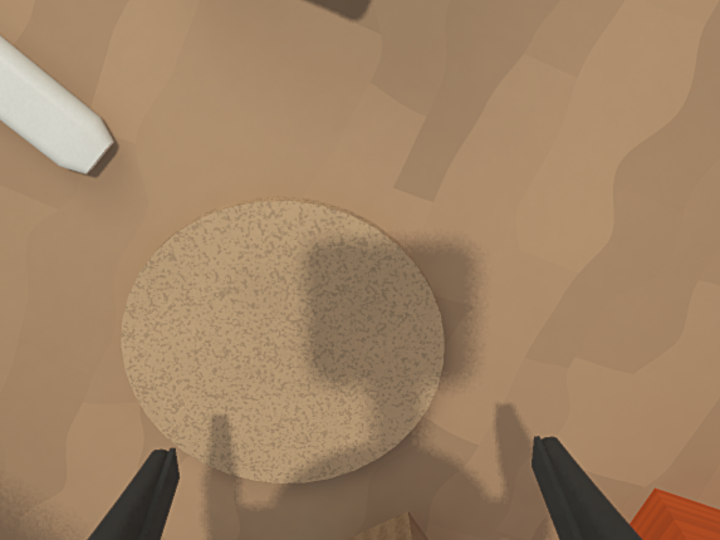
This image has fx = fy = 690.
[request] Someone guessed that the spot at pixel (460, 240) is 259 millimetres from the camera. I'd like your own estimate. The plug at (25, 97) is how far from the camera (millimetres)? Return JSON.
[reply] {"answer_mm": 164}
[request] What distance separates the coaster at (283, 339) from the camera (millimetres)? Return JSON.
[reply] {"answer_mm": 197}
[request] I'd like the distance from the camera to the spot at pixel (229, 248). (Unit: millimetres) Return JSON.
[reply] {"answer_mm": 185}
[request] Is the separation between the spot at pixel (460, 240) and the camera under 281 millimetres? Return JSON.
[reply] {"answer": true}
